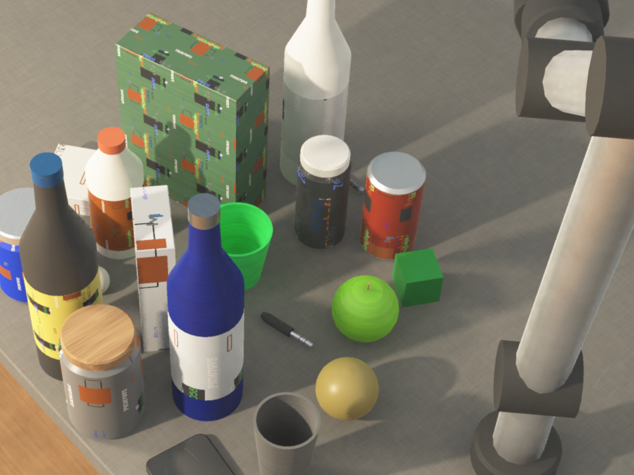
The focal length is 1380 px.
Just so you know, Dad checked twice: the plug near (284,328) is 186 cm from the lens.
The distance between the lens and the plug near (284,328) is 186 cm.
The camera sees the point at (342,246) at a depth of 197.7 cm.
